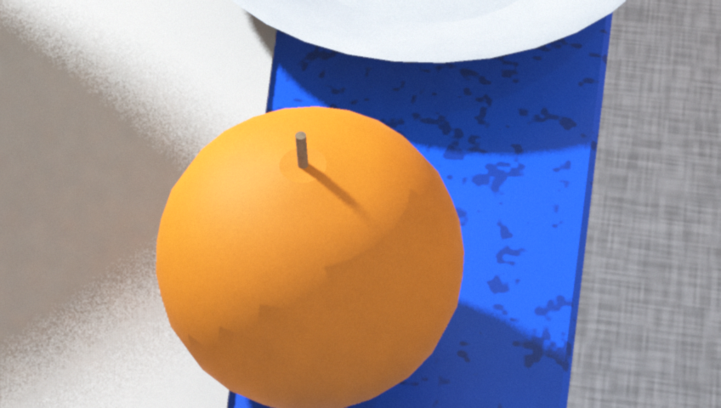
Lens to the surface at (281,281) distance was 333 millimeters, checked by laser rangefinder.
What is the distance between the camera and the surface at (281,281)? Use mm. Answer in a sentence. You said it's 333 millimeters.
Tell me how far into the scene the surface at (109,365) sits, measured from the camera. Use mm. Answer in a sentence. That's 393 millimeters.
